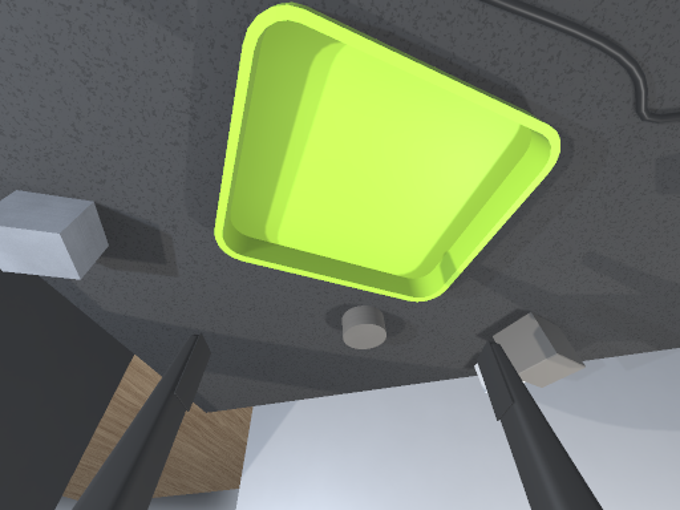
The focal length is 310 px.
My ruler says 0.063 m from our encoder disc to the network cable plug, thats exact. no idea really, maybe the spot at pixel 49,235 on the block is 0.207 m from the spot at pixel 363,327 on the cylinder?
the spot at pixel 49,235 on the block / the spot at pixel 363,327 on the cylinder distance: 0.255 m.
